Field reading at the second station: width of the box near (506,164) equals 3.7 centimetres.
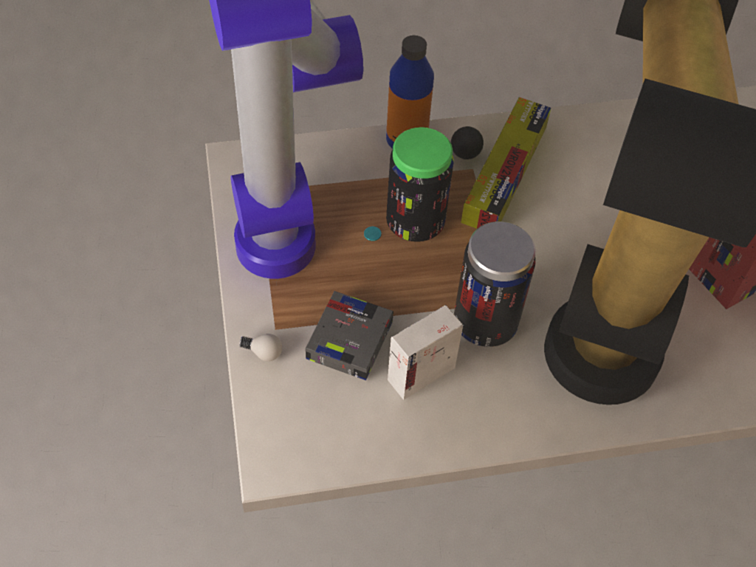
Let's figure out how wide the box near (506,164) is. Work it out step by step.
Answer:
True size ≈ 3.7 cm (your figure)
No estimate is needed, so the answer is 3.7 cm.
